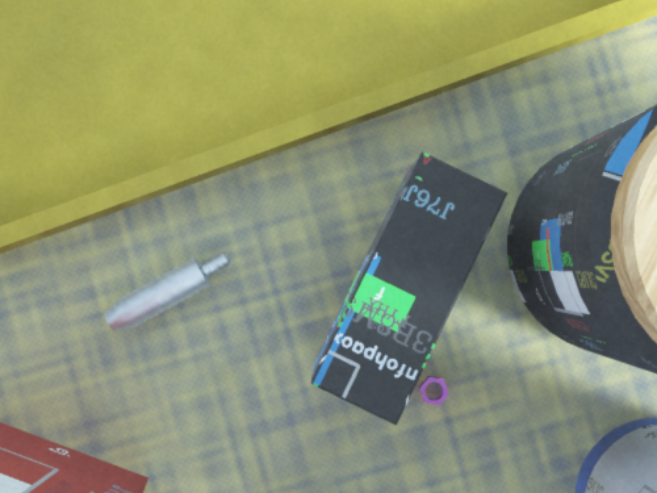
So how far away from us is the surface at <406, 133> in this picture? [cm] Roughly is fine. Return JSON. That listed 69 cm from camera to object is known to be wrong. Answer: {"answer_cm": 39}
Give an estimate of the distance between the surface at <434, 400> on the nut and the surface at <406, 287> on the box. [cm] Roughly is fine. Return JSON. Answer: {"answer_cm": 9}
